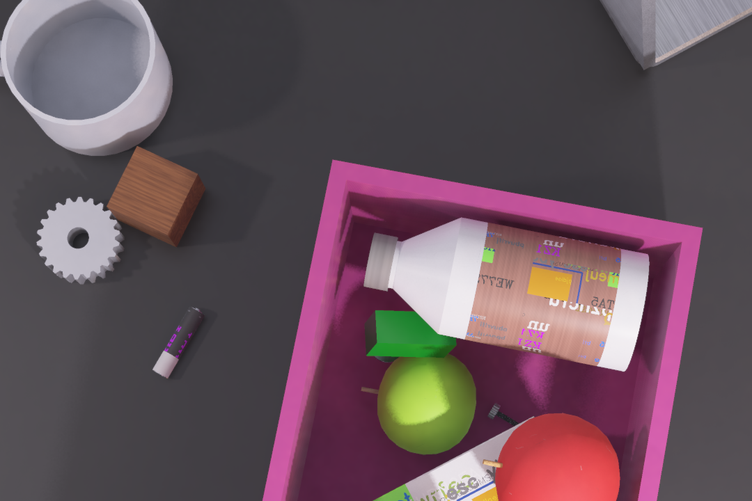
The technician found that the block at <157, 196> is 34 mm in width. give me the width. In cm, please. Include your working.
Actual span = 3.4 cm, as given
There's nothing to calculate: the width is 3.4 cm.
